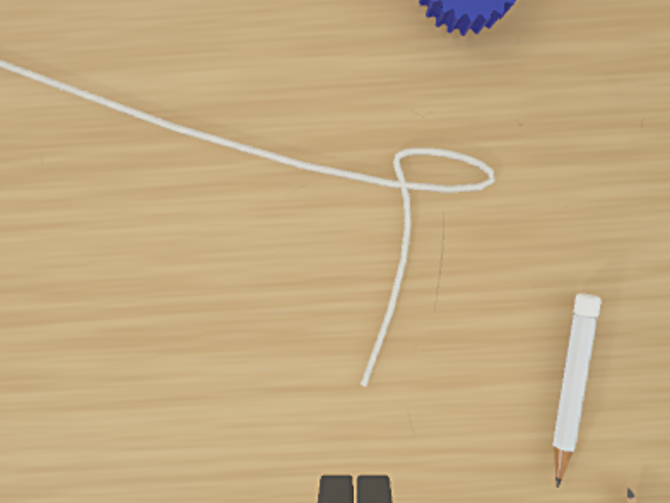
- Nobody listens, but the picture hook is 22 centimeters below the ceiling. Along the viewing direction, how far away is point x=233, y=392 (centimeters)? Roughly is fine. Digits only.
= 28
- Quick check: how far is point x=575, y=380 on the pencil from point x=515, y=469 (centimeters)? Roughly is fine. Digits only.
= 5
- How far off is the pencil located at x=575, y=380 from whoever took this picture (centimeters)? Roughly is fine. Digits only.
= 26
